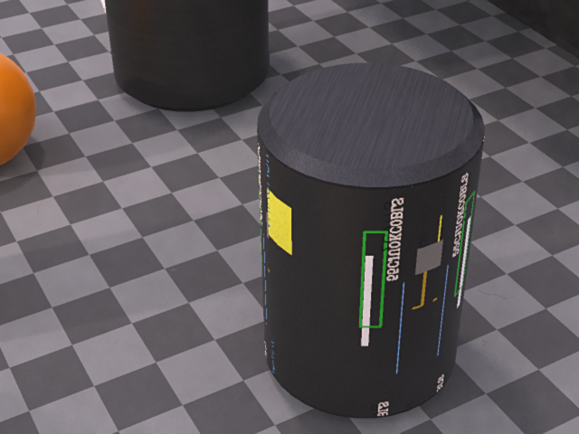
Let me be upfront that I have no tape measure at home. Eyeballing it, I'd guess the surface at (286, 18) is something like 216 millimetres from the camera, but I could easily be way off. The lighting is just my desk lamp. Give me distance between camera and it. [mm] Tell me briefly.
Approximately 624 mm.
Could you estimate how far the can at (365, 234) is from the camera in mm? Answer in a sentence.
It's about 305 mm away.
